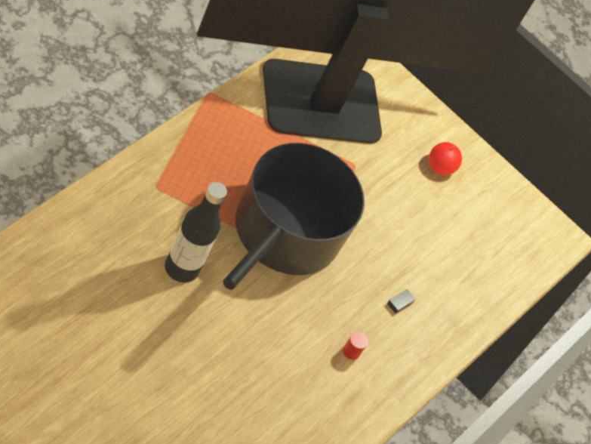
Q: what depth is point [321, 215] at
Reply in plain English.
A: I'd estimate 2.82 meters.
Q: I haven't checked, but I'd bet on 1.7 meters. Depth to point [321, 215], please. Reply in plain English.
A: Approximately 2.82 meters.
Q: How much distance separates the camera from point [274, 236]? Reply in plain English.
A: Roughly 2.62 meters.
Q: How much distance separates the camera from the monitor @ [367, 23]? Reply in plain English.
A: About 2.75 meters from the camera.
